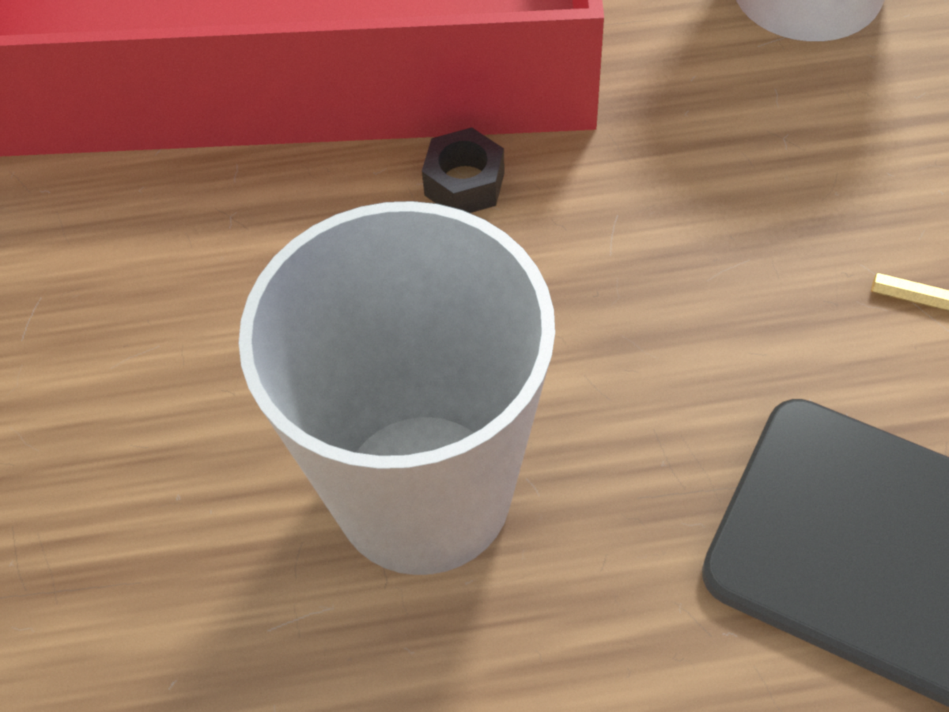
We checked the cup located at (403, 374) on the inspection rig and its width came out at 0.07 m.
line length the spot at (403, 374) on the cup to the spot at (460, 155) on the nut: 0.1 m
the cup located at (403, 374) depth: 0.36 m
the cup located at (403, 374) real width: 0.07 m
